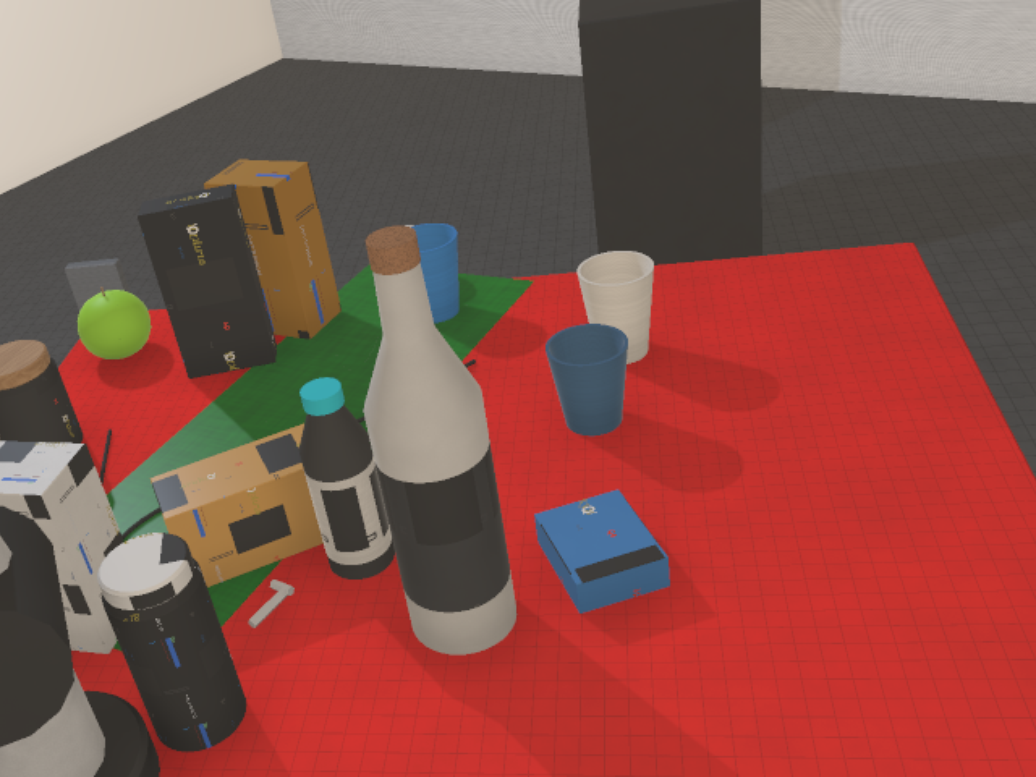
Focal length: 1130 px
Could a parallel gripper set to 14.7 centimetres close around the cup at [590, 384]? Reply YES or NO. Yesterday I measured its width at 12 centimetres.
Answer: YES
